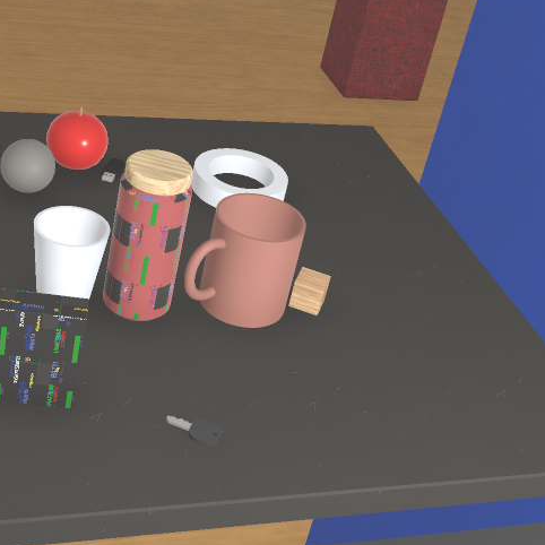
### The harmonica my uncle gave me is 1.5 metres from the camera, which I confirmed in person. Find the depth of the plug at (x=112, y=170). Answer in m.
1.225 metres

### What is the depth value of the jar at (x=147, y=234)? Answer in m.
0.961 metres

